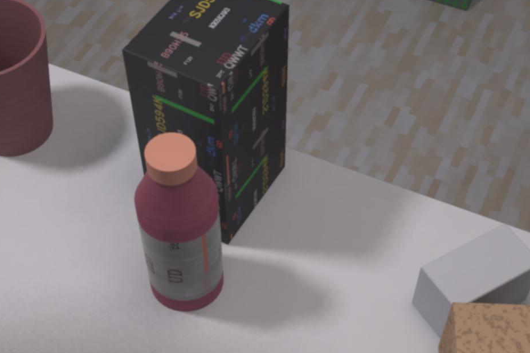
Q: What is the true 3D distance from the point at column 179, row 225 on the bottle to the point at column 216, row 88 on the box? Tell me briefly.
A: Approximately 3.4 in.
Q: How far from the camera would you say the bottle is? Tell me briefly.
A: Approximately 21.3 in.
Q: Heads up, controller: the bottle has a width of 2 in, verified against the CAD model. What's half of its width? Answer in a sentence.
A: Going by the figure you gave, it's 1 in.
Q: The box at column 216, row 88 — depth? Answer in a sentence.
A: It's 20.7 in away.
